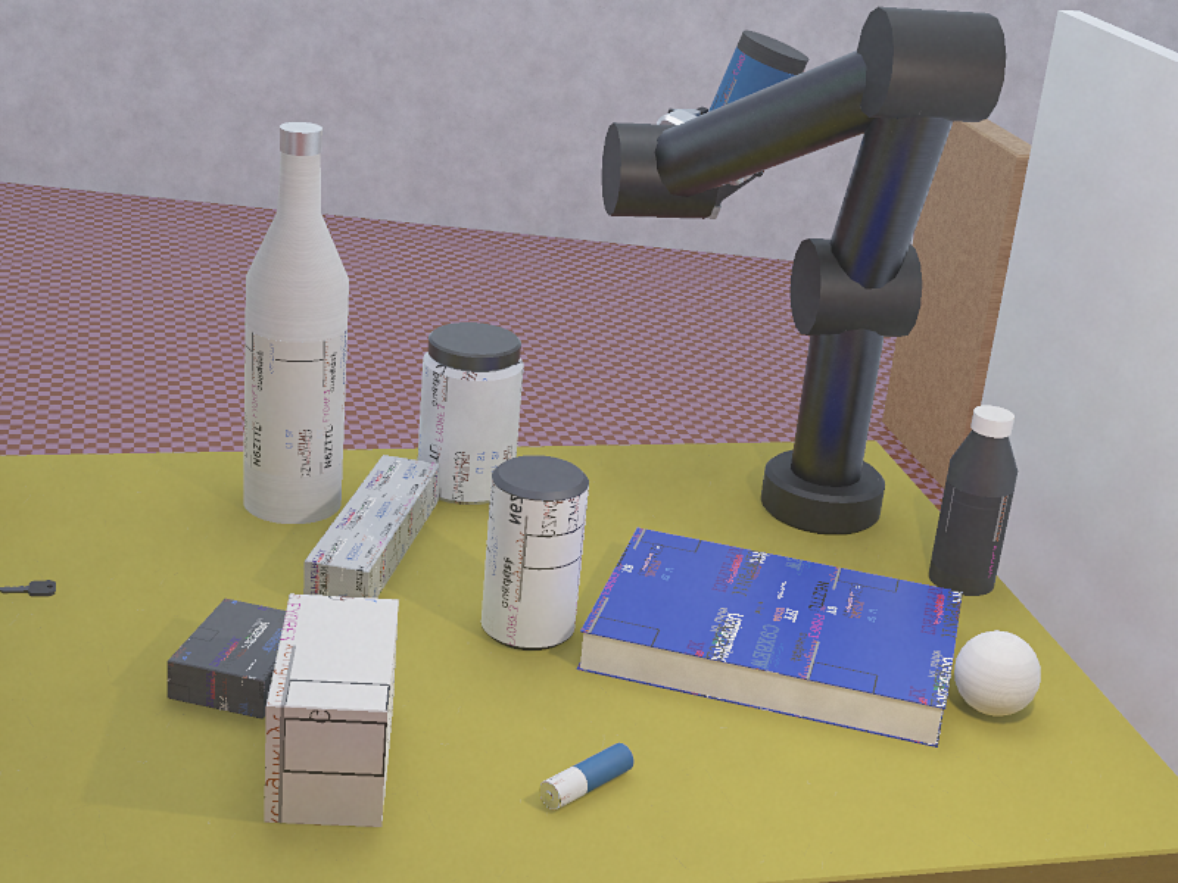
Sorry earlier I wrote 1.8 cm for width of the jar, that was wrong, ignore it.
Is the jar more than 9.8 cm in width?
Nope
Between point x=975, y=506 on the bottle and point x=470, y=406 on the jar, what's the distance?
Around 39.2 cm, point to point.
